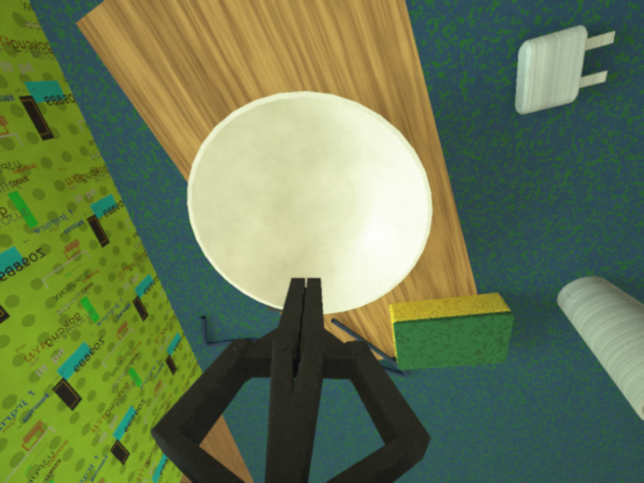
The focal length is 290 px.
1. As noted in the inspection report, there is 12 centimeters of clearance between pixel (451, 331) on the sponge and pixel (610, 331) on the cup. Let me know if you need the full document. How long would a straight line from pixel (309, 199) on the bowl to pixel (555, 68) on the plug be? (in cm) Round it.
About 19 centimeters
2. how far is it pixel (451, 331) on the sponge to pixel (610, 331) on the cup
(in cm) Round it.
12 centimeters
